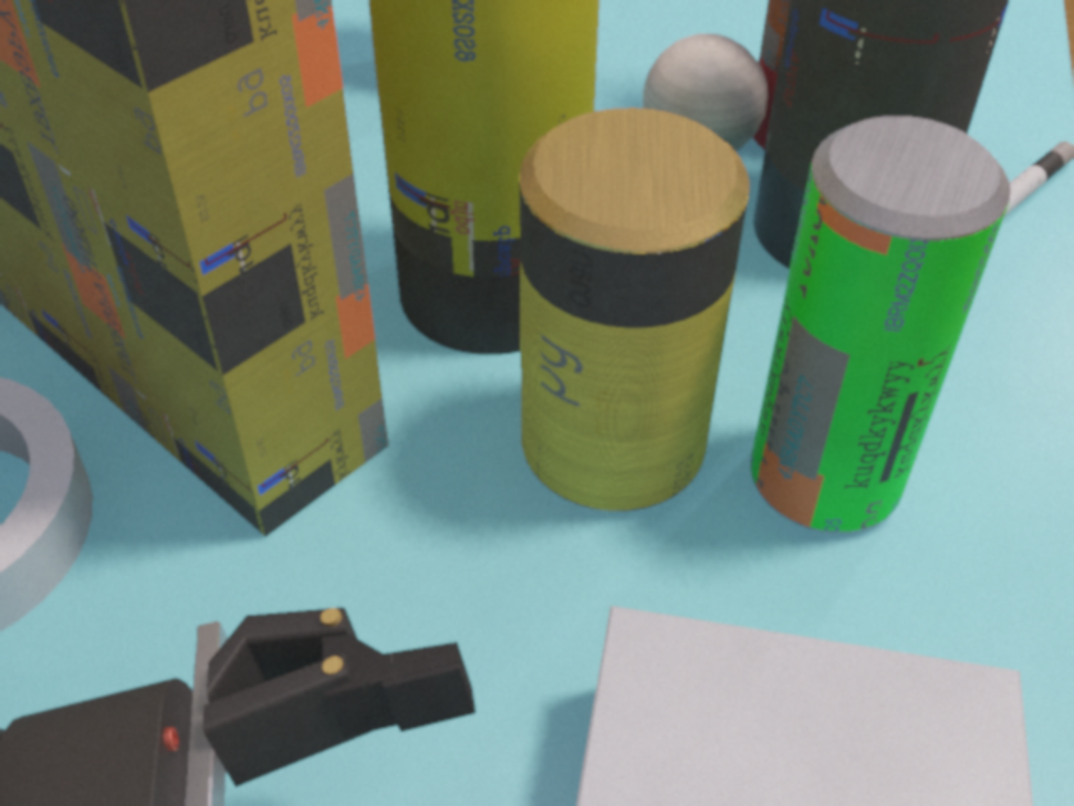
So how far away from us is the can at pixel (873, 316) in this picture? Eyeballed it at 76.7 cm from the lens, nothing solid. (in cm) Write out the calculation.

Actual size: about 5.2 cm
Endpoints: (785, 293), (954, 354)
Size in the image = sqrt((954 - 785)^2 + (354 - 293)^2) = 180 px
Focal length: about 1200 px
Distance from the camera = focal length * actual size / size in the image = 1200 * 5.2 / 180 = 34.7 cm
